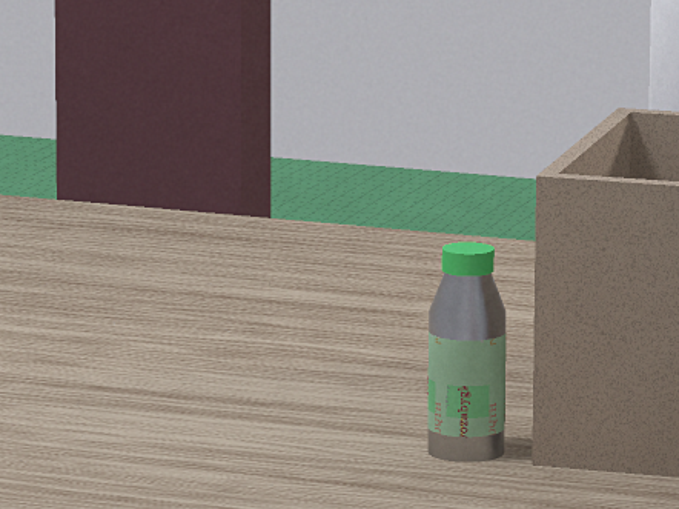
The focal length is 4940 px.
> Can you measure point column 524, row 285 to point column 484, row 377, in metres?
0.43 metres
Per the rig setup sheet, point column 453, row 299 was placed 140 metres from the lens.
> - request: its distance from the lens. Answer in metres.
140 metres can't be right. It looks like about 2.83 metres.
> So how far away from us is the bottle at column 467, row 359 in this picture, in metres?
2.83 metres
